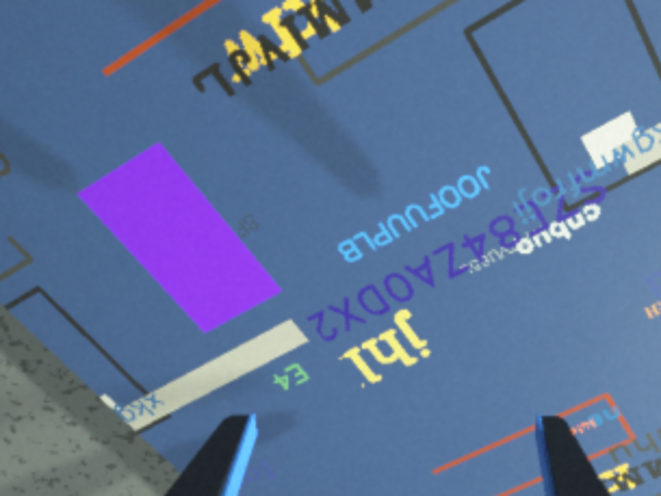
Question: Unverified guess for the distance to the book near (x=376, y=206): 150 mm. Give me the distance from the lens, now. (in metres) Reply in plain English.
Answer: Its depth is about 0.156 m.

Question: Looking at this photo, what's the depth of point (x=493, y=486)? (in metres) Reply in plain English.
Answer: Roughly 0.191 m.

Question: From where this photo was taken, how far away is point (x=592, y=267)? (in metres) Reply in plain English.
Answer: I'd estimate 0.155 m.

